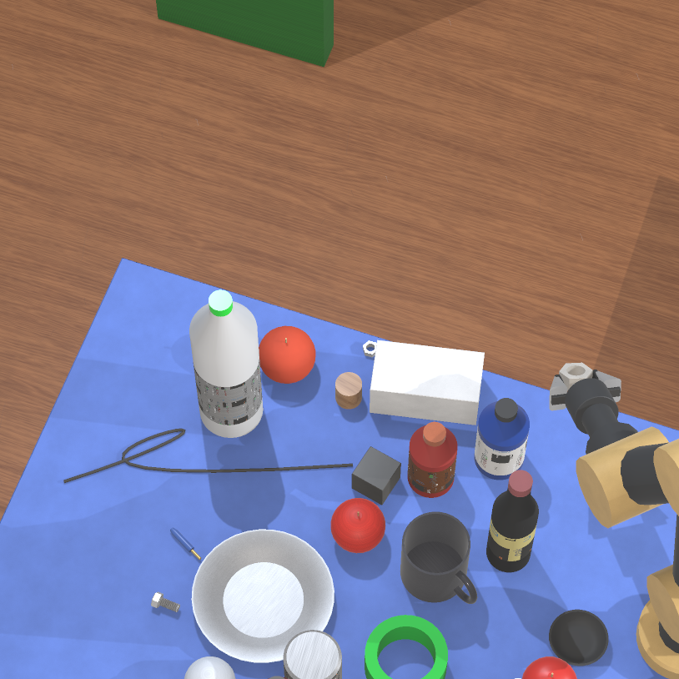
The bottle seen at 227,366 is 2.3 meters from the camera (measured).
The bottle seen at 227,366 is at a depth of 2.3 meters.
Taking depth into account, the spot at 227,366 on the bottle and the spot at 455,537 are 0.3 meters apart.
